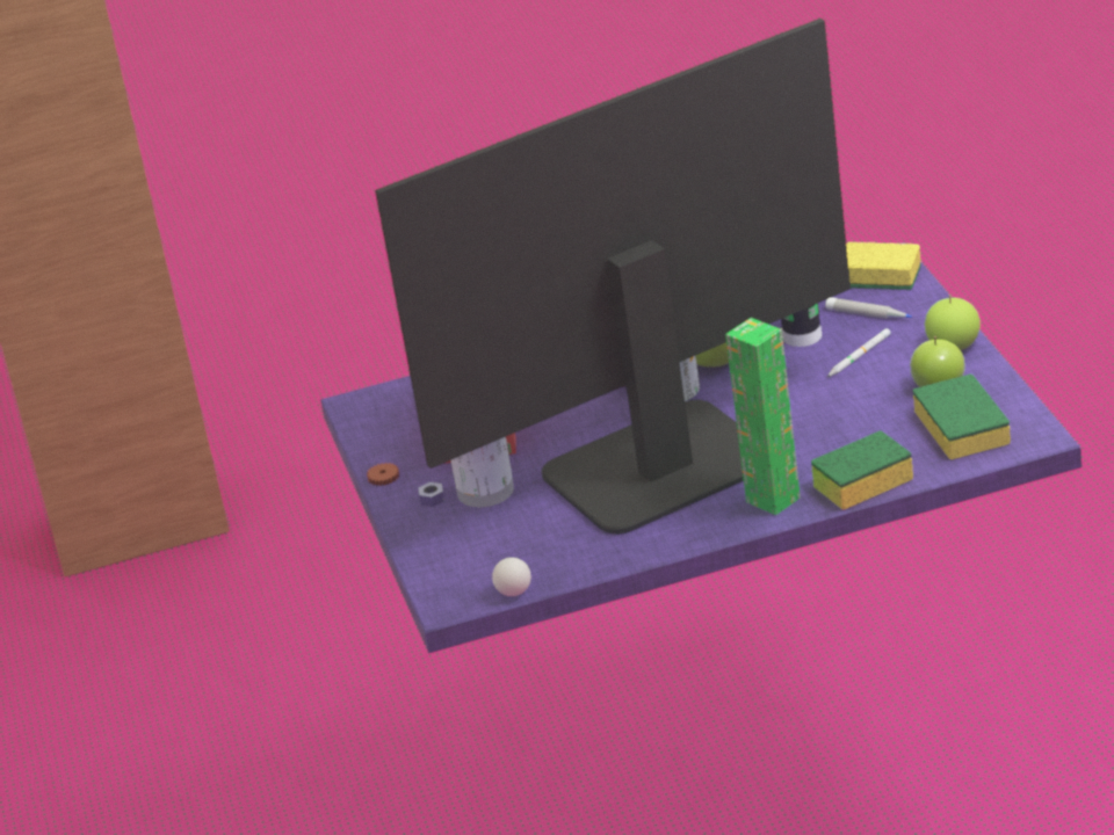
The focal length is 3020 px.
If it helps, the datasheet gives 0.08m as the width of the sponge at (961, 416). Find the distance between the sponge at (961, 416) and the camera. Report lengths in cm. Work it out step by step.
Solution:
Physical size ≈ 8.0 cm (as stated)
Endpoints: (925, 426), (996, 407)
Apparent size = sqrt((996 - 925)^2 + (426 - 407)^2) = 73 px
Distance = focal length * physical size / apparent size = 3020 * 8.0 / 73 = 331.0 cm
